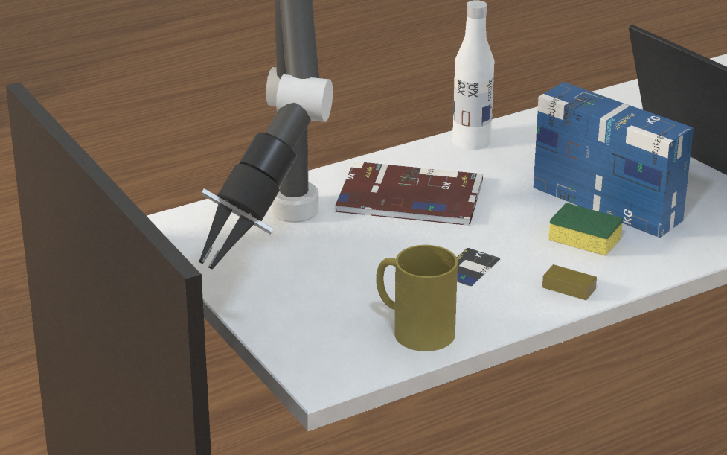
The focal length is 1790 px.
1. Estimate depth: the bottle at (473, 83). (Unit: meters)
2.71 m.
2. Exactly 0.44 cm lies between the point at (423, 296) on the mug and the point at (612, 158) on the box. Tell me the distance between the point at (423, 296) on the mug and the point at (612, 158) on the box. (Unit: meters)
0.44 cm can't be right. It looks like about 0.44 m.
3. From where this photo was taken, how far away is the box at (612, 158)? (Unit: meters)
2.55 m.
